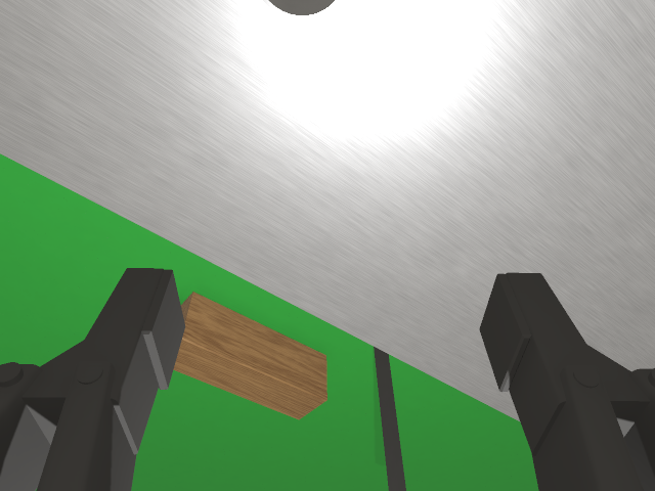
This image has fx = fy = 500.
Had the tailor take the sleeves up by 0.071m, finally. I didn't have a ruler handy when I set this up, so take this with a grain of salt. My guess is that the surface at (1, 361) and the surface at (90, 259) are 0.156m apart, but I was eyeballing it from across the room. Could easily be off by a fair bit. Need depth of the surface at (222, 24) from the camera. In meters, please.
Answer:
0.415m
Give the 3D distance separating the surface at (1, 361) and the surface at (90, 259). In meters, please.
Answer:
0.763m
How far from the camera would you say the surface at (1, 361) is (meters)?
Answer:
2m
